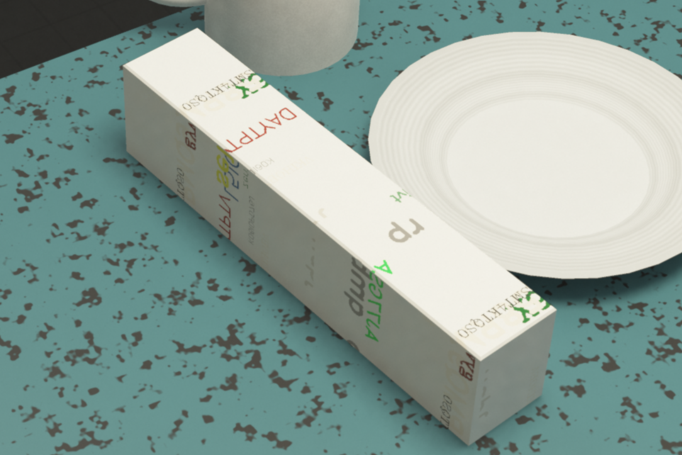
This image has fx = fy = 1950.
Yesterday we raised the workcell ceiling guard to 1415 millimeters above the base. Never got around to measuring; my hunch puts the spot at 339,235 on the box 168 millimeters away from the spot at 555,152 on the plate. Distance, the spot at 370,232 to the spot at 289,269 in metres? 0.045 m
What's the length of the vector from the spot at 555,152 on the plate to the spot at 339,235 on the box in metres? 0.133 m
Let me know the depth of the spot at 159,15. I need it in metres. 1.969 m
